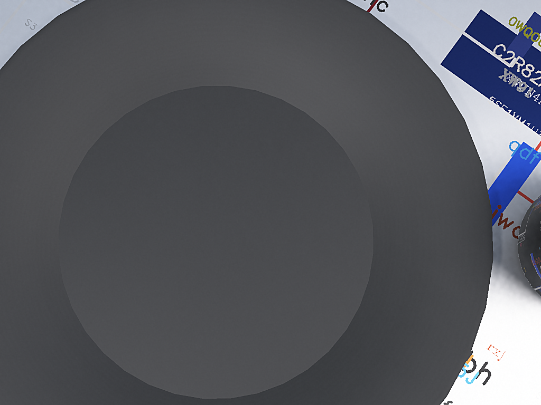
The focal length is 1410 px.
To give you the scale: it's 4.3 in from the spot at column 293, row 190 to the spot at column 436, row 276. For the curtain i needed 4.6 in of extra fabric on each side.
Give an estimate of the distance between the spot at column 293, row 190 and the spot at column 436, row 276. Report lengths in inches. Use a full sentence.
The 3D distance between the spot at column 293, row 190 and the spot at column 436, row 276 comes to 4.3 in.

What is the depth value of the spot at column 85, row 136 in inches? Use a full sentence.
The spot at column 85, row 136 sits 36.6 in from the camera.

